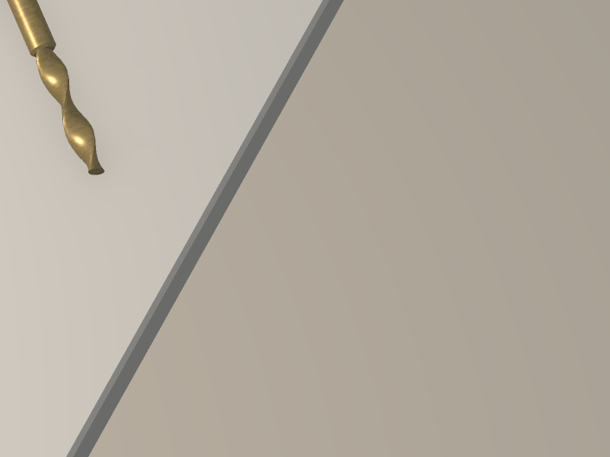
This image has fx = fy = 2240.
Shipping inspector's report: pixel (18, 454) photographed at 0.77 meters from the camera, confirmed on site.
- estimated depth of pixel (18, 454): 0.77 meters
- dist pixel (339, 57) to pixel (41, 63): 0.643 meters
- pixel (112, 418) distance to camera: 1.376 meters
